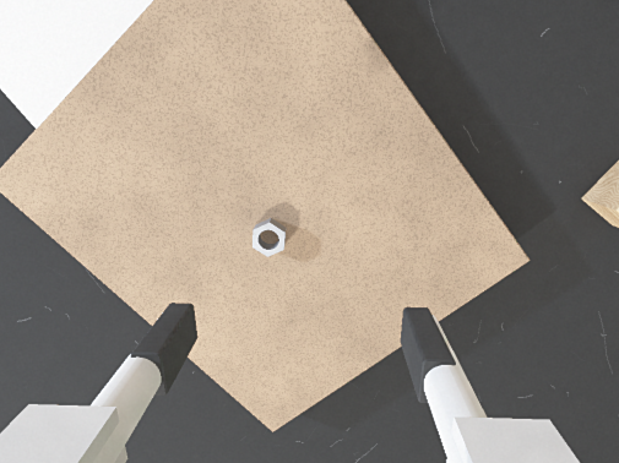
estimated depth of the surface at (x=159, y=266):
241 mm
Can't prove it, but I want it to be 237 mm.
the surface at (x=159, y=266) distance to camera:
241 mm
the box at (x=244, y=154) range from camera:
217 mm
